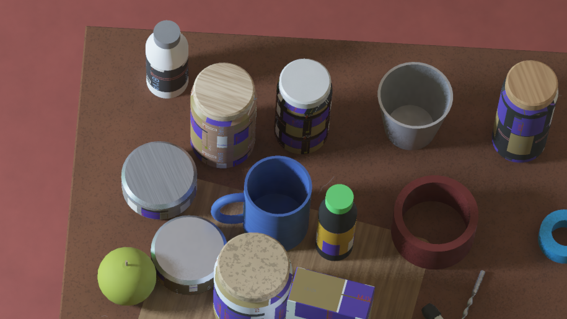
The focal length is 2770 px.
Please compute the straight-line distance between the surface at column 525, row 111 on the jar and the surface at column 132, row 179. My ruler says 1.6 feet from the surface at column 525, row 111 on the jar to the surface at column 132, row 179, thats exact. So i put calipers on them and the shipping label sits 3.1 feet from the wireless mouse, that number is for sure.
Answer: 1.6 feet
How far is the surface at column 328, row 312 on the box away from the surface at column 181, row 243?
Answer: roughly 0.9 feet
